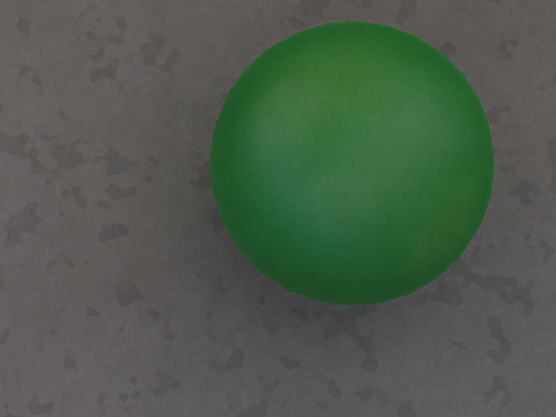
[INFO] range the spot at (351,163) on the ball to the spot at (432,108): 14 mm
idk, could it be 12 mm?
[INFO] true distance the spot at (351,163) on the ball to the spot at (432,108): 14 mm
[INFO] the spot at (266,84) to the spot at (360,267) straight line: 28 mm
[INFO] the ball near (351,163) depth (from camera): 416 mm
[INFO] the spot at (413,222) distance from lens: 419 mm
